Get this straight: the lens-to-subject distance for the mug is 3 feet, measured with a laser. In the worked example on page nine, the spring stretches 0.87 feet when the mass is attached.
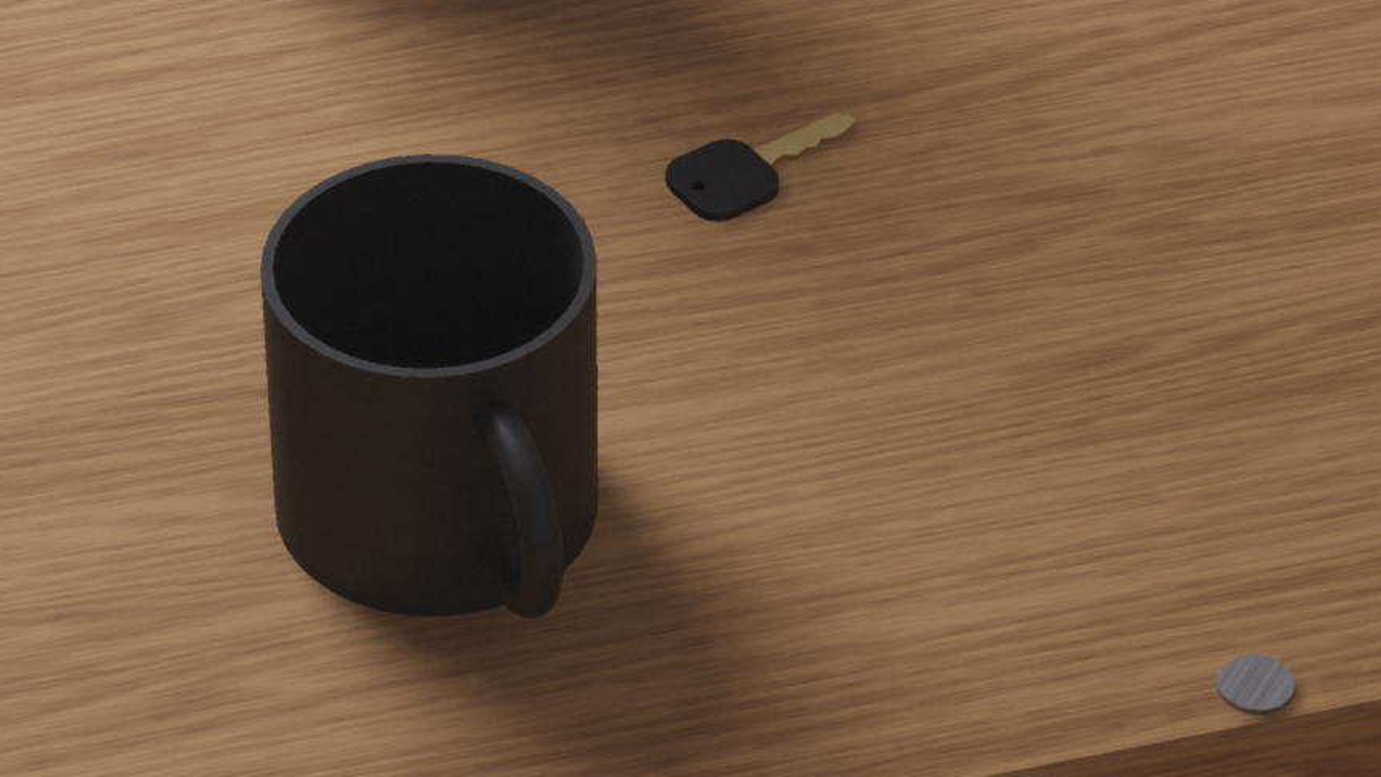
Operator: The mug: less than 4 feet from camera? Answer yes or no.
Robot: Yes
